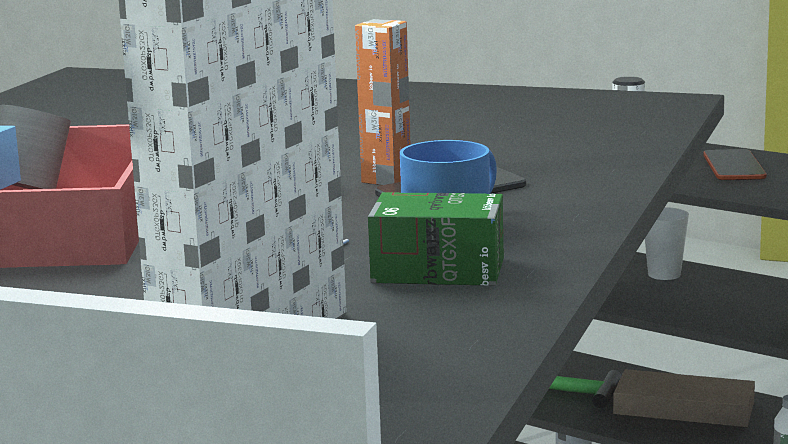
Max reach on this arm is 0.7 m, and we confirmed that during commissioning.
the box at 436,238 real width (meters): 0.12
